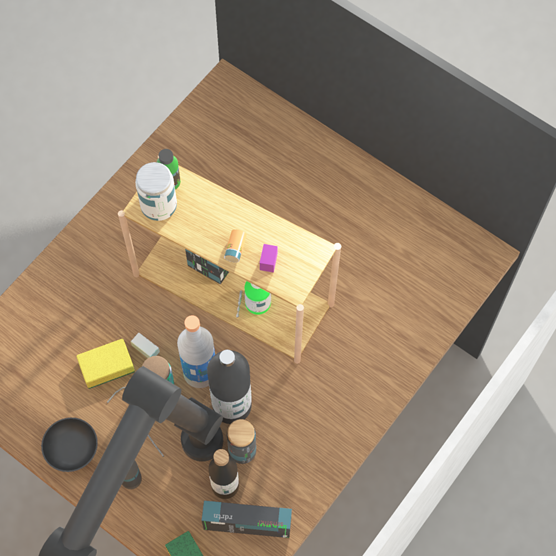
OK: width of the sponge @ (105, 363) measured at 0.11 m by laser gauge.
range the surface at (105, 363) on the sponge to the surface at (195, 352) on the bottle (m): 0.27
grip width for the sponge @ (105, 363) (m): 0.11
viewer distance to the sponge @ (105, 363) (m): 2.67
